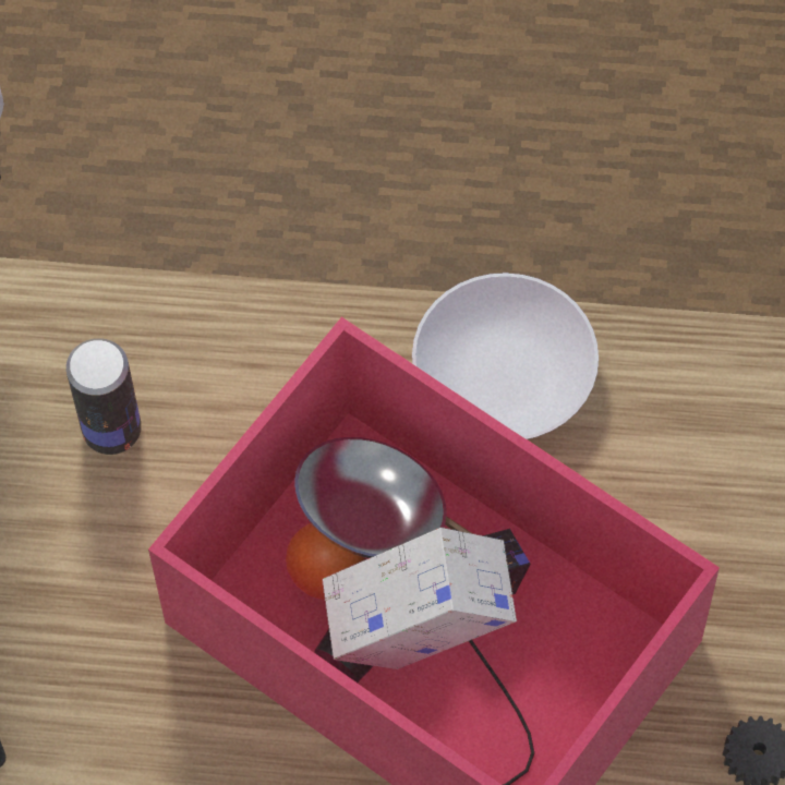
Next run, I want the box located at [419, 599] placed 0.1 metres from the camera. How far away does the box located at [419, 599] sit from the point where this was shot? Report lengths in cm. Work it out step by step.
True size ≈ 15.2 cm
Opposite edges: (331, 633), (506, 563)
Size in the image = sqrt((506 - 331)^2 + (633 - 563)^2) = 188 px
Focal length ≈ 2990 px
Depth = focal length * true size / size in the image = 2990 * 15.2 / 188 = 241.7 cm
